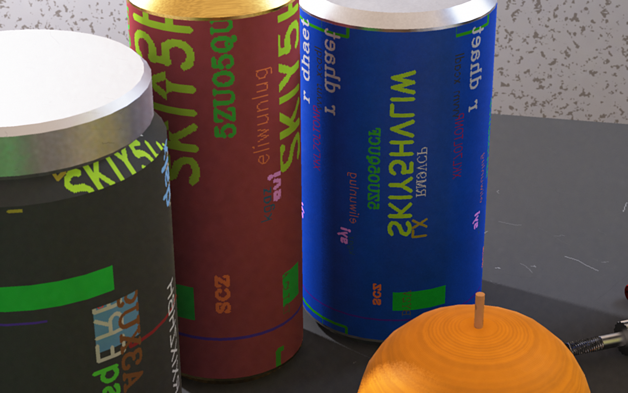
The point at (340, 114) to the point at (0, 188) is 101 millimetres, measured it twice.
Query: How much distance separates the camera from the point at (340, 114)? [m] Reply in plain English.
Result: 0.347 m.
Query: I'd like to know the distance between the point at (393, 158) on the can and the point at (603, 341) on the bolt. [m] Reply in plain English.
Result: Straight line: 0.076 m.
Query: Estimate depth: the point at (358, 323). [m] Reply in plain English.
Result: The depth is 0.371 m.
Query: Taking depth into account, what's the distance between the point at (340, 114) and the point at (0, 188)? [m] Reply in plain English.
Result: I get 0.101 m.
